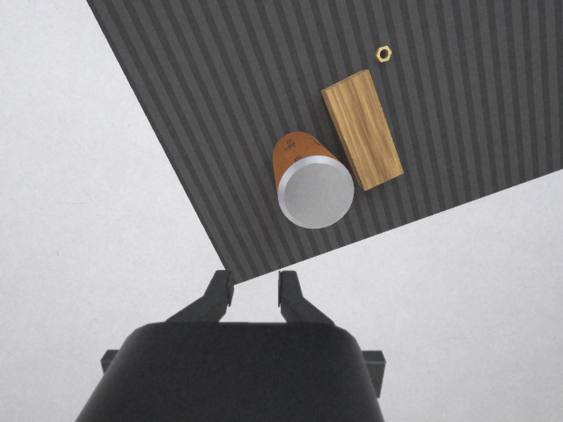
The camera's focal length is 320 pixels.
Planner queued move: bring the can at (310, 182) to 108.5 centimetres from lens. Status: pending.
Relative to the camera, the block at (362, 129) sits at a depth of 30.7 centimetres.
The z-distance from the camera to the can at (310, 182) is 21.1 centimetres.
